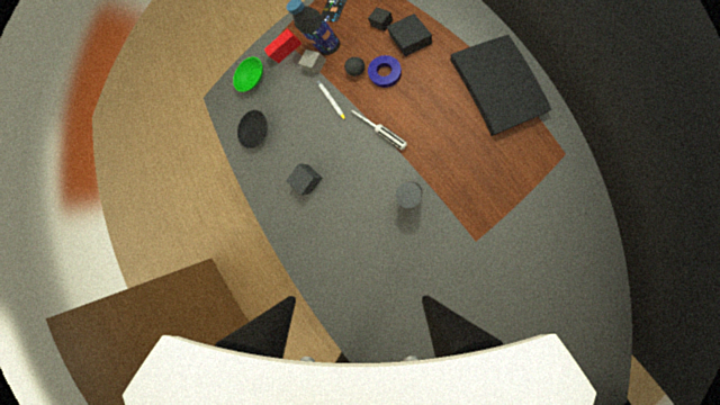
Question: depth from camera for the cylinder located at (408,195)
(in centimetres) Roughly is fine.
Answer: Around 39 cm.

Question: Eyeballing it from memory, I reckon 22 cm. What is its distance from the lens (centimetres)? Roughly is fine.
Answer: Roughly 39 cm from the viewpoint.

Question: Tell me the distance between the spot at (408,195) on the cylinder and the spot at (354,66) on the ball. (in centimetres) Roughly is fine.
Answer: I'd say 28 cm.

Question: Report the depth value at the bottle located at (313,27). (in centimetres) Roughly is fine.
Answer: About 38 cm from the camera.

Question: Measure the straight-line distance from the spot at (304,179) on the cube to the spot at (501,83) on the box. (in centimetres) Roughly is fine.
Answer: My estimate is 43 cm.

